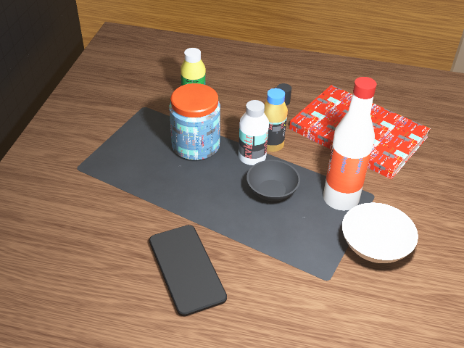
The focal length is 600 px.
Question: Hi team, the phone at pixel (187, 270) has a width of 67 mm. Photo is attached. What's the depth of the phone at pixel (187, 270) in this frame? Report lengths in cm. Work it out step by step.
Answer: True span ≈ 6.7 cm, as given
Endpoints: (164, 279), (209, 260)
Span in pixels = √((209 − 164)² + (279 − 260)²) = 49 px
Distance from the camera = focal length × true span / span in pixels = 600 × 6.7 / 49 = 82.0 cm
